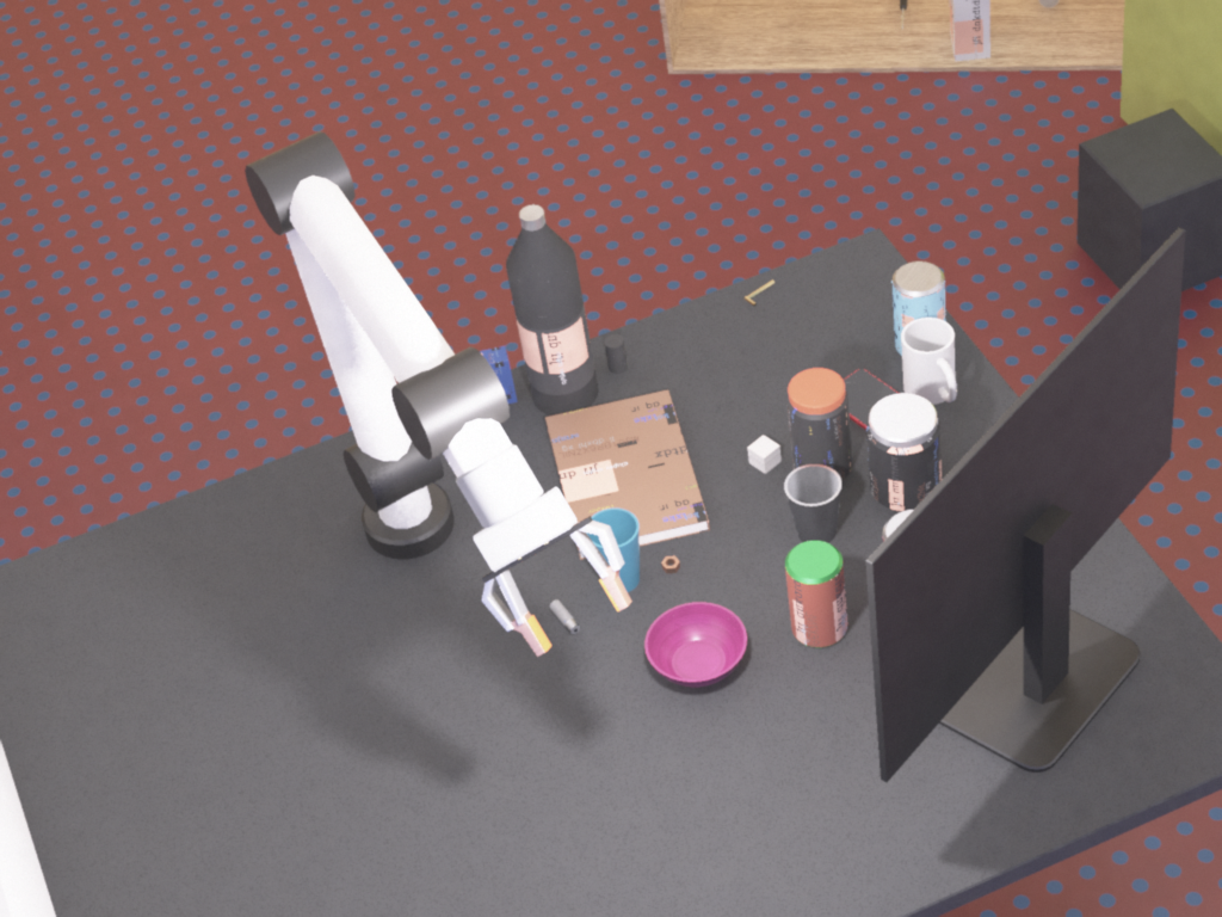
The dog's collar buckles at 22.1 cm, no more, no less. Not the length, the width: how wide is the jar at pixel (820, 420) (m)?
0.07 m

